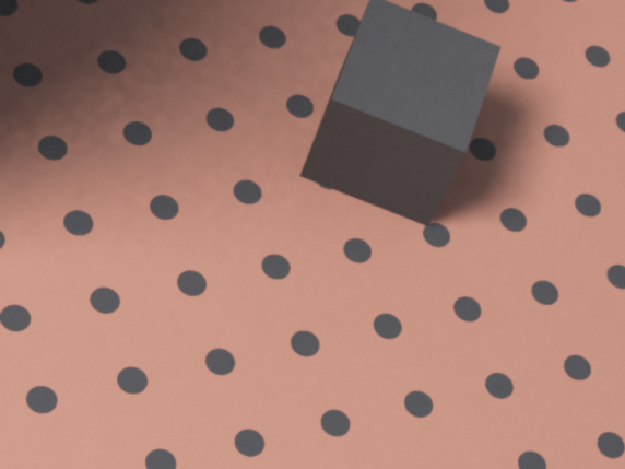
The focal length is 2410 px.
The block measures 5 centimeters across.
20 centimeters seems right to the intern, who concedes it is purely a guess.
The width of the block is 5 centimeters.
